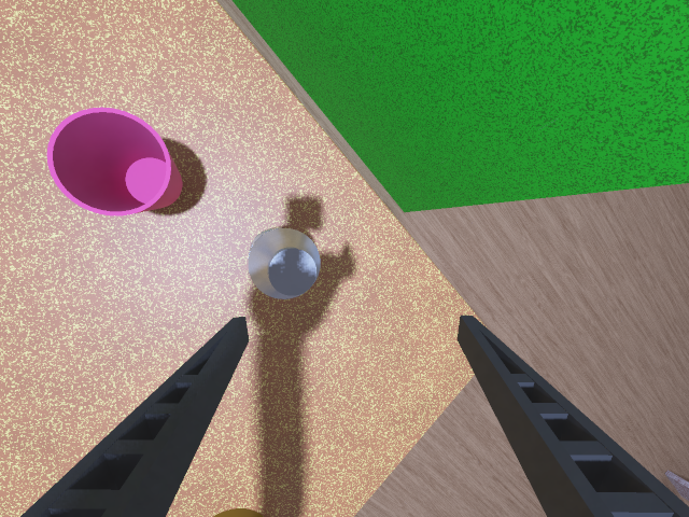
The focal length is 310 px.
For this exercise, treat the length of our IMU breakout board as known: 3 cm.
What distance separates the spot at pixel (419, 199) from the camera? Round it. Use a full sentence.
The depth of the spot at pixel (419, 199) is 108 cm.
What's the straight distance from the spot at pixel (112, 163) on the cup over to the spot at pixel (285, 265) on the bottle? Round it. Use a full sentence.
Going straight from the spot at pixel (112, 163) on the cup to the spot at pixel (285, 265) on the bottle covers 20 cm.
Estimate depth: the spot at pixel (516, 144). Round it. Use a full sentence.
The spot at pixel (516, 144) is at a depth of 61 cm.
